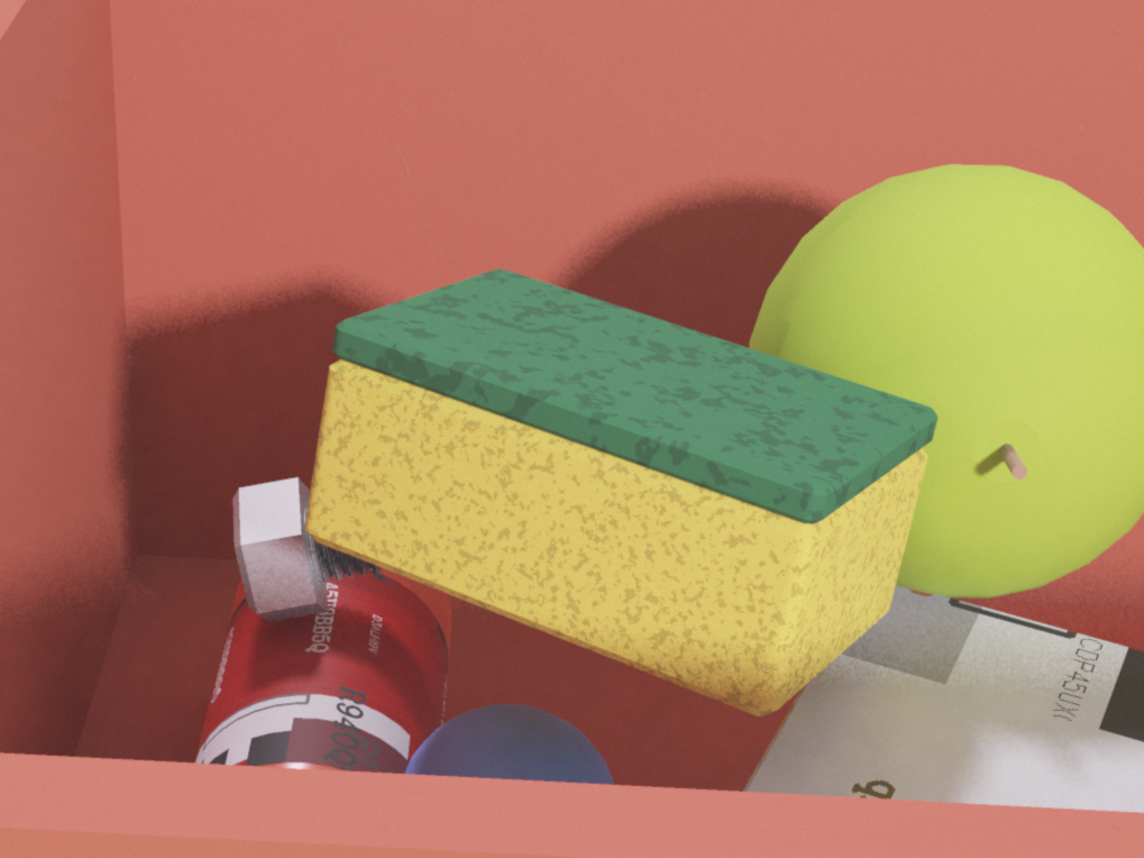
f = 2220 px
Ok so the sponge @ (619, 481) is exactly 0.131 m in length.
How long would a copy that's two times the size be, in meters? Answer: 0.262 m
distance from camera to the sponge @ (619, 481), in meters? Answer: 0.442 m
